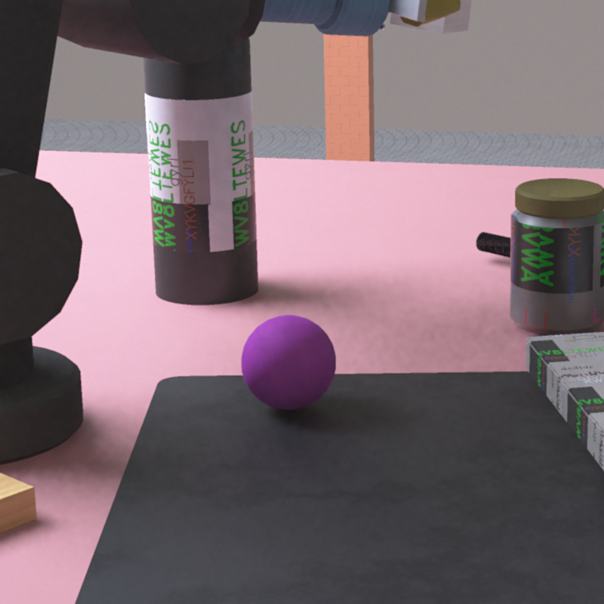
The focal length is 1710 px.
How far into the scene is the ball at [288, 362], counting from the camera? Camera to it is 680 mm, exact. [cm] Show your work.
Distance from the camera ≈ 68.0 cm (given)
No estimate is needed, so the answer is 68.0 cm.
